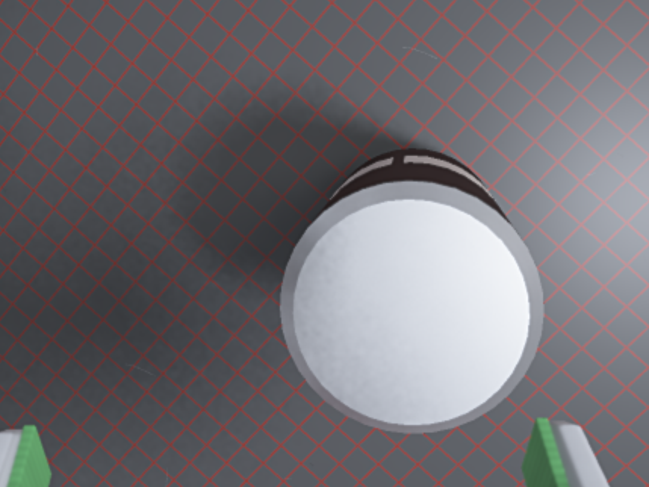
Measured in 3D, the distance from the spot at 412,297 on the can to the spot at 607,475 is 177 mm.
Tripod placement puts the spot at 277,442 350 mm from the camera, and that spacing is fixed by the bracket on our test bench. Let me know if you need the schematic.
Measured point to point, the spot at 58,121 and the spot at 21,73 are 25 mm apart.
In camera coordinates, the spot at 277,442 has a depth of 350 mm.
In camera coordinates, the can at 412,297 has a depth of 205 mm.
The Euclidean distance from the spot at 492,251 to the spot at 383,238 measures 27 mm.
